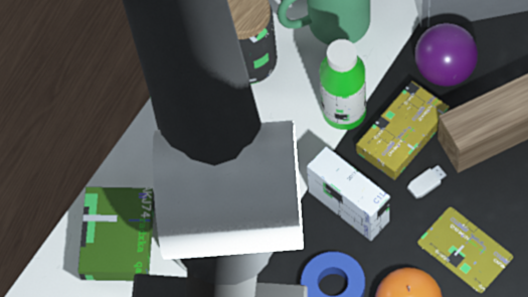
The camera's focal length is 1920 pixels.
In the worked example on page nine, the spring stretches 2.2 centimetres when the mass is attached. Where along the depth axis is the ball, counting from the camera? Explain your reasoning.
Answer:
True size ≈ 6.5 cm
Opposite edges: (415, 55), (477, 55)
Size in pixels = 477 − 415 = 62 px
Depth = focal length × true size ÷ size in pixels = 1920 × 6.5 ÷ 62 = 201.3 cm
